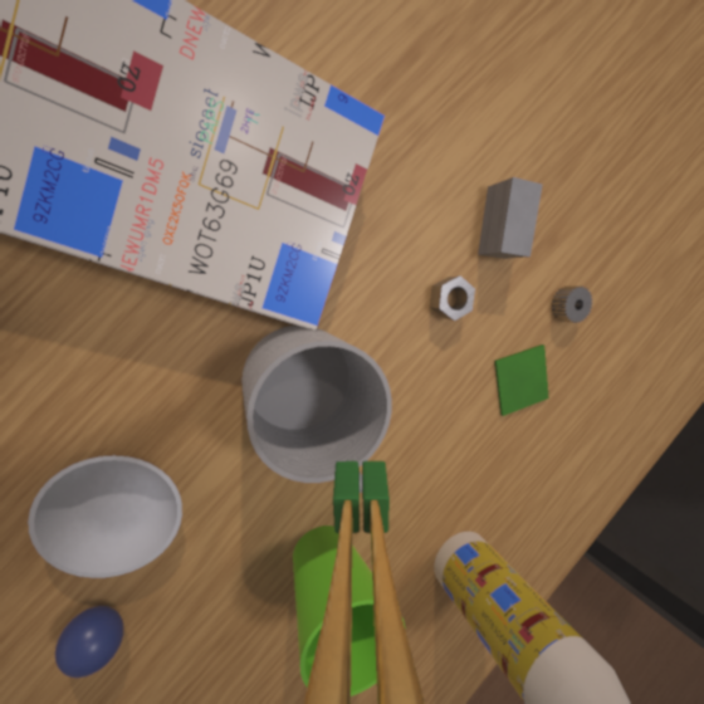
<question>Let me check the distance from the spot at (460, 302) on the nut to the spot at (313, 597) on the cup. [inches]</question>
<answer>10 inches</answer>
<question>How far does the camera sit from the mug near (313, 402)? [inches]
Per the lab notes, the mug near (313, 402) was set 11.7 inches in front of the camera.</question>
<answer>11.7 inches</answer>
